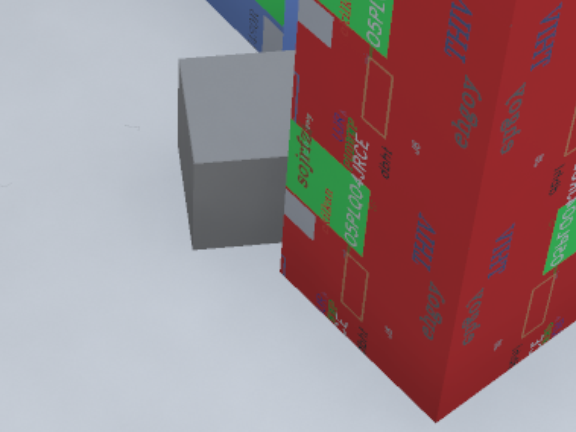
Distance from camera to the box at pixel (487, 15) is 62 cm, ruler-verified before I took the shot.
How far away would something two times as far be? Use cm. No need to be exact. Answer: 124 cm
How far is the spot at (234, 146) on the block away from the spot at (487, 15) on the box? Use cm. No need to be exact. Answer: 20 cm
